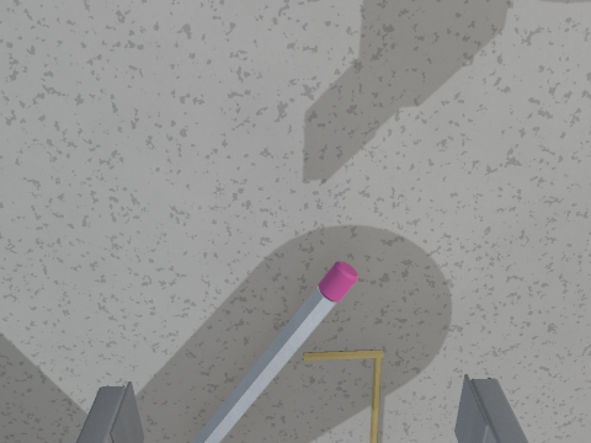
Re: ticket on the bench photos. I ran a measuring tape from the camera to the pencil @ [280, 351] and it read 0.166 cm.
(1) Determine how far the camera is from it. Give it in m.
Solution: That 0.166 cm doesn't fit this picture. I'd estimate 0.166 metres.
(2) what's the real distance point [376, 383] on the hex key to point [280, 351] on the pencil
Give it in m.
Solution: 0.039 metres
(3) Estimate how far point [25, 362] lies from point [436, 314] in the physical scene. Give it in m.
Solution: 0.142 metres
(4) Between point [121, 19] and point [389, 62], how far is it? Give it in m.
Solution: 0.071 metres
